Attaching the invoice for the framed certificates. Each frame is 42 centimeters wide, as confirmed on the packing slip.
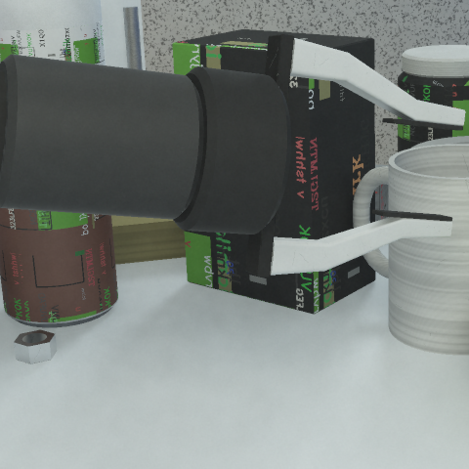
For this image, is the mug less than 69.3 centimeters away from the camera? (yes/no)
yes

